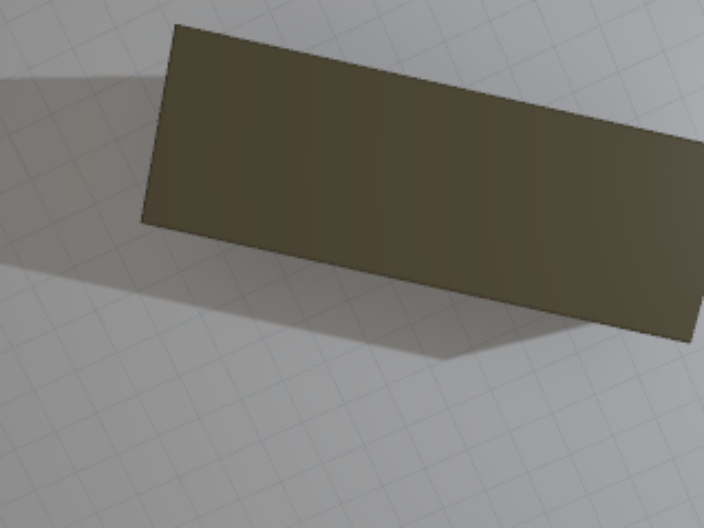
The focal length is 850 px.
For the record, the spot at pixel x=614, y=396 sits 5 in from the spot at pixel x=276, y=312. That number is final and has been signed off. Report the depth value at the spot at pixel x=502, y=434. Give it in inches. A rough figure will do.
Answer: 12 in.
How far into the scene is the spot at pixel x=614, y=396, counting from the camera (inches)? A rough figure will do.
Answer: 12 in.
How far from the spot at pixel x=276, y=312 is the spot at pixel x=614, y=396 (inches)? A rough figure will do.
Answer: 5 in.
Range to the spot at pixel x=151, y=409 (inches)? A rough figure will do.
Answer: 12 in.
